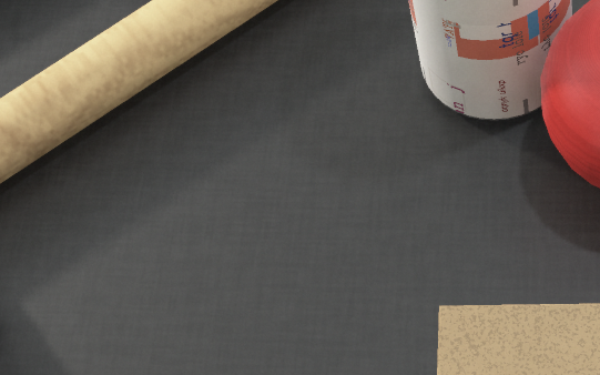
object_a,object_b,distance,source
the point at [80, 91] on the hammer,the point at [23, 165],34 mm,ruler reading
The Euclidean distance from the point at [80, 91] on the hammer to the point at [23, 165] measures 34 mm.
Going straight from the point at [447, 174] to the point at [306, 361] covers 84 mm.
